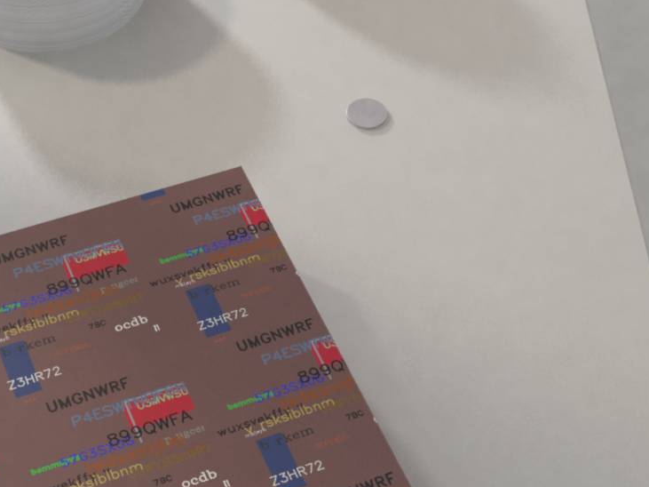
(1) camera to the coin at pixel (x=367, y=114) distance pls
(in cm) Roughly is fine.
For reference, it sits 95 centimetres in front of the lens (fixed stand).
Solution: 95 centimetres
